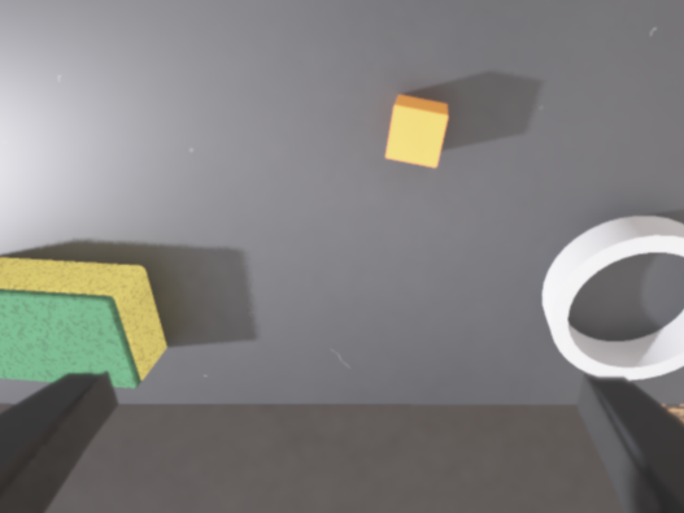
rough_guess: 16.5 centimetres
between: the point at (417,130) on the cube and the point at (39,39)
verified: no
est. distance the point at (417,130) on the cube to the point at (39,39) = 19.1 centimetres
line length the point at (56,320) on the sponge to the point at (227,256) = 10 centimetres
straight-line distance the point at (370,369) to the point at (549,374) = 11.8 centimetres
